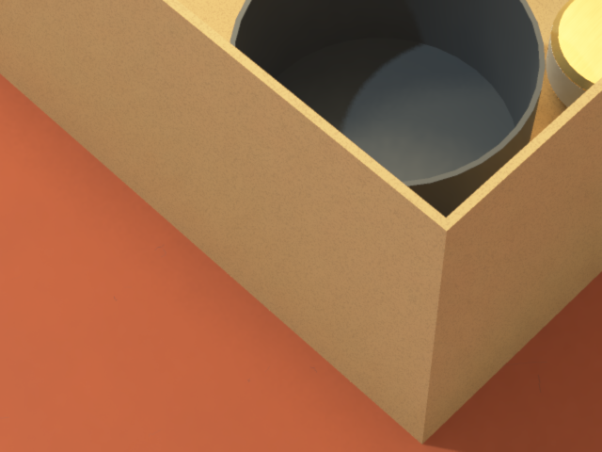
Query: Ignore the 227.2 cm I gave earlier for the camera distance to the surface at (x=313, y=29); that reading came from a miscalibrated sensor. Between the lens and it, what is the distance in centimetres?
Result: The surface at (x=313, y=29) is at a depth of 105.9 cm.
